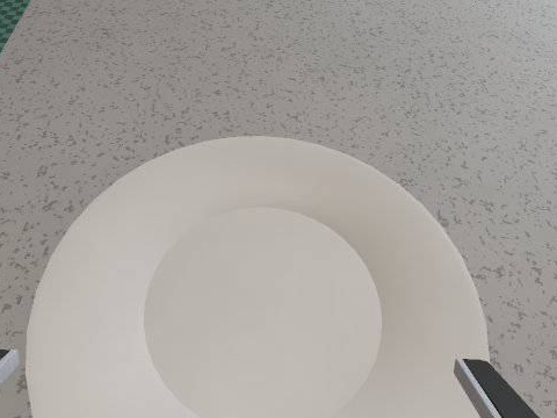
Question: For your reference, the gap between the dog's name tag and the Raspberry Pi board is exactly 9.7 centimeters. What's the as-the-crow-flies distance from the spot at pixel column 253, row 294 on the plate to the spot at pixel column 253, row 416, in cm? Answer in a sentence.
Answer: The spot at pixel column 253, row 294 on the plate and the spot at pixel column 253, row 416 are 4.6 centimeters apart.

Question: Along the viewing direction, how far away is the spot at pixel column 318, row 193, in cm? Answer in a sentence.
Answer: Measured from the camera, the spot at pixel column 318, row 193 is 19.8 centimeters away.

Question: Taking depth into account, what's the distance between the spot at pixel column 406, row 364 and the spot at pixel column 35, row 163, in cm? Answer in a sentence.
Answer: The segment joining the spot at pixel column 406, row 364 and the spot at pixel column 35, row 163 has a length of 19.9 centimeters.

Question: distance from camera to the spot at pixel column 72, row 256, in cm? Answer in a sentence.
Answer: The distance between the lens and the spot at pixel column 72, row 256 is 16.1 centimeters.

